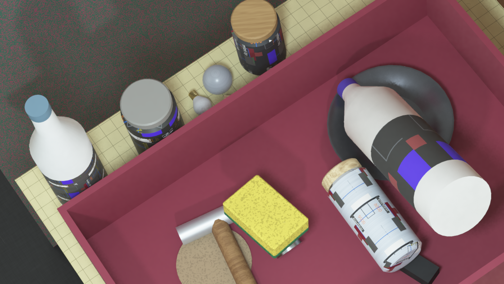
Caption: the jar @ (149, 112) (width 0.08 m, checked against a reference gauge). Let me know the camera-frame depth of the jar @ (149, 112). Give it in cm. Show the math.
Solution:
Real size = 8.0 cm (given)
Edge pixels: (124, 123), (175, 100)
Apparent size = sqrt((175 - 124)^2 + (123 - 100)^2) = 56 px
Focal length: about 1600 px
Depth = focal length * real size / apparent size = 1600 * 8.0 / 56 = 228.6 cm
